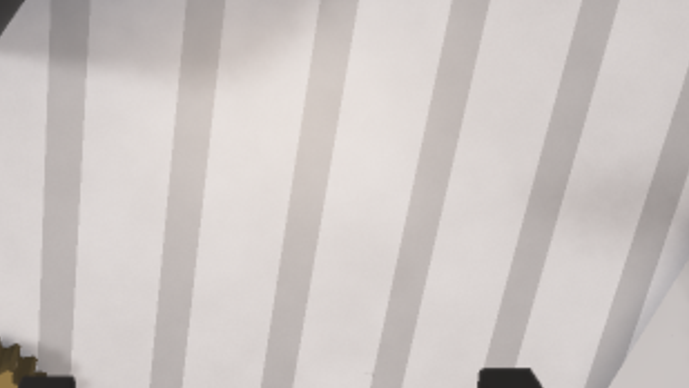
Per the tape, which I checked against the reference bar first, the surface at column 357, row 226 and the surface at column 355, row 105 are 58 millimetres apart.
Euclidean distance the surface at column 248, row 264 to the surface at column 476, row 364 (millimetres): 126
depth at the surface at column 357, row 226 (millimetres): 405
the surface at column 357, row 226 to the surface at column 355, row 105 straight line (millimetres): 58
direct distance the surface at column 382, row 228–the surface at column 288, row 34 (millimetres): 101
